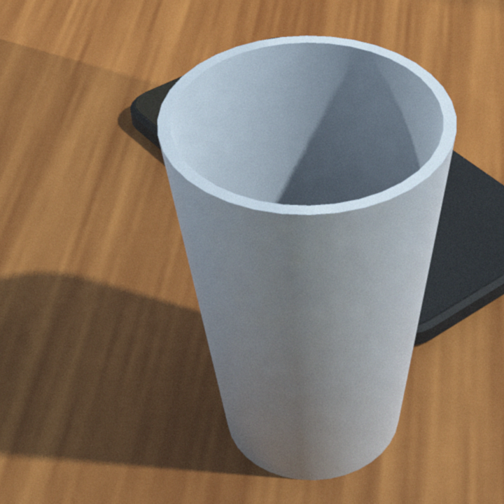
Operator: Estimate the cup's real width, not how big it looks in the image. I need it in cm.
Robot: approx. 6 cm
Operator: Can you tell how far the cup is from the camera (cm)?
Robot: approx. 30 cm
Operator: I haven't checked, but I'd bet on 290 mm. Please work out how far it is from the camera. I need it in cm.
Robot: approx. 30 cm
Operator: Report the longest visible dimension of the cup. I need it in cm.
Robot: approx. 11.4 cm
